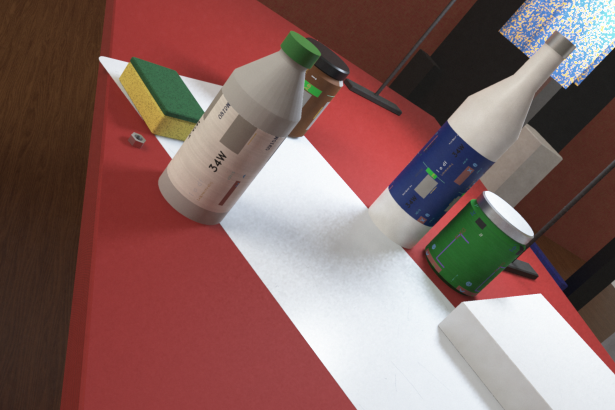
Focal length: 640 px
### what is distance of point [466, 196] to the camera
Roughly 119.7 cm

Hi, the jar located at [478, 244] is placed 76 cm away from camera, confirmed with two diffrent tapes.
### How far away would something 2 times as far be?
152 cm

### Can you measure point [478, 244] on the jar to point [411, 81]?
Roughly 273.8 cm

